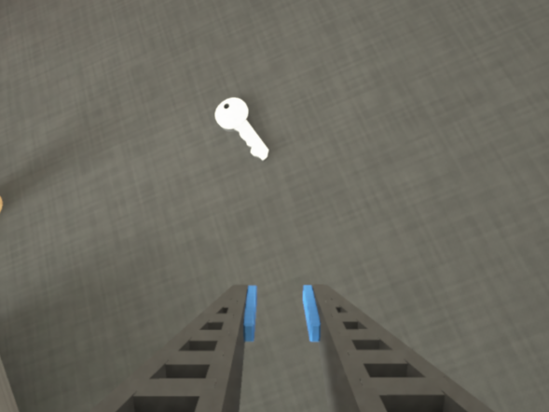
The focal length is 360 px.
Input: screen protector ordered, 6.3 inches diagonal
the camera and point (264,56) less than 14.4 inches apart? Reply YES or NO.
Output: YES
